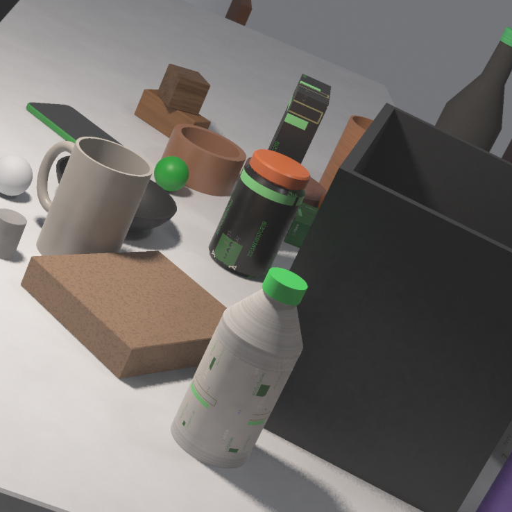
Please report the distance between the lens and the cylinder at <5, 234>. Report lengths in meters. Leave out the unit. 0.998
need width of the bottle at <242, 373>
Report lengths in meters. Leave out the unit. 0.062
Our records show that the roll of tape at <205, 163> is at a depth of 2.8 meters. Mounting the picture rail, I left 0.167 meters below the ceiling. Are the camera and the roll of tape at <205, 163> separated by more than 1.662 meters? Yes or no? yes
